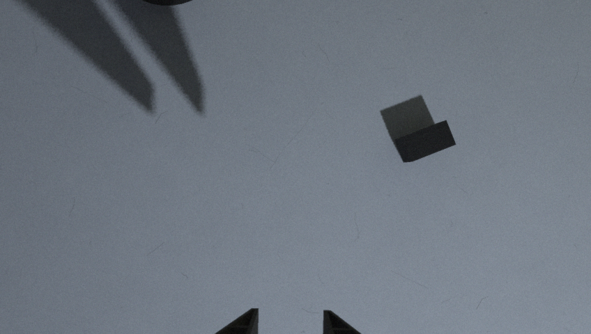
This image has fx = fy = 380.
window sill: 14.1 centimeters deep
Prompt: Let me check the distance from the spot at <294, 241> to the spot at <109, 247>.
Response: 13.6 centimeters

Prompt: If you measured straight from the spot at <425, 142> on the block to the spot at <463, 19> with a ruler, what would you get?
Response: 10.4 centimeters

